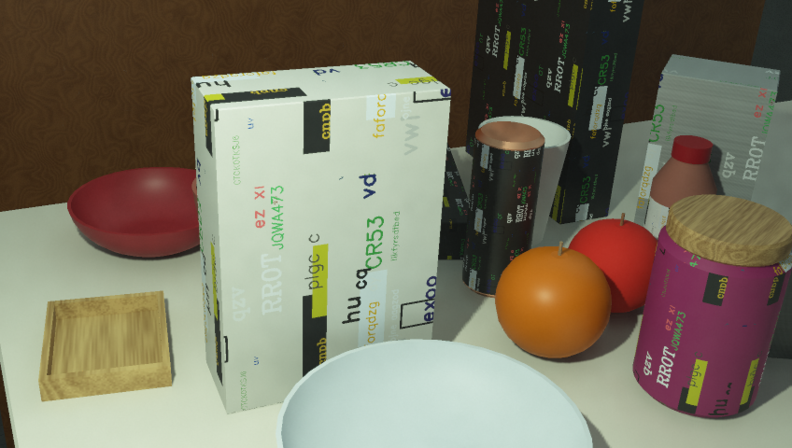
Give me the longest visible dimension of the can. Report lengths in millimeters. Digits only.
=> 140
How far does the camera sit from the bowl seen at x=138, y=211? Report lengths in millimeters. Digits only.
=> 823
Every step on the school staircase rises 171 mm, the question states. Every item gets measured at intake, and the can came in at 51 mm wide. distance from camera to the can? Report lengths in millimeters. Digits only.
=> 691
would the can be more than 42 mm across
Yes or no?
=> yes
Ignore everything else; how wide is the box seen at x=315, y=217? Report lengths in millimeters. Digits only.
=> 152
